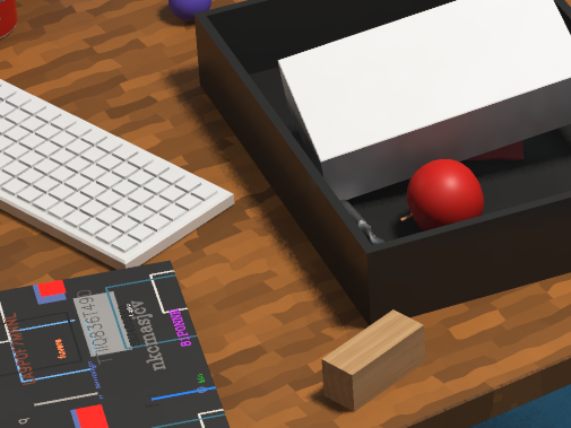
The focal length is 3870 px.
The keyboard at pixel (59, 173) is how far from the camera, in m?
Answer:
3.31
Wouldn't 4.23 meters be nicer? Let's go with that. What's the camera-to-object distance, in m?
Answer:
3.31
